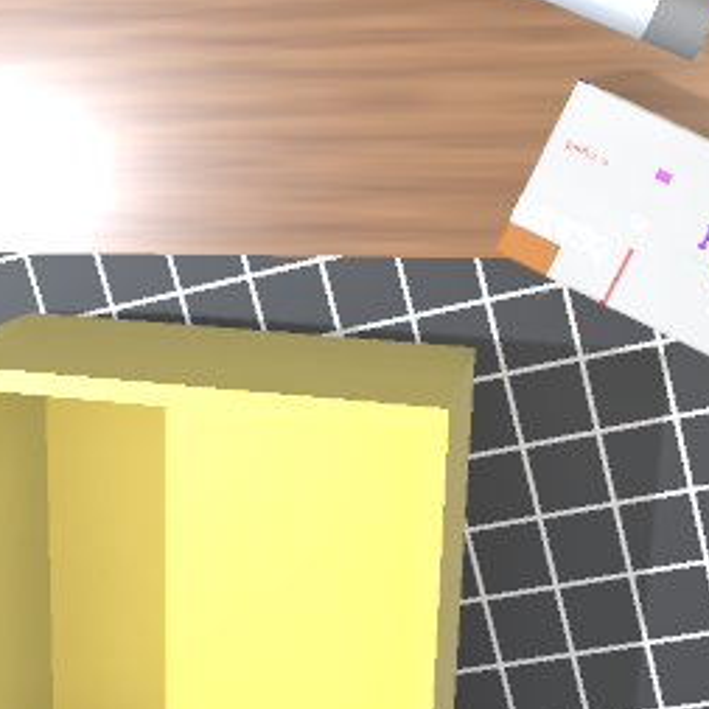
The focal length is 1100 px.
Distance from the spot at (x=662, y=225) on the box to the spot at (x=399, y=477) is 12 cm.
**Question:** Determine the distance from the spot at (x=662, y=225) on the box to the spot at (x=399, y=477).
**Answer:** I get 12 cm.

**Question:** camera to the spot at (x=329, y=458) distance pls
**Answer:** The depth is 36.8 cm.

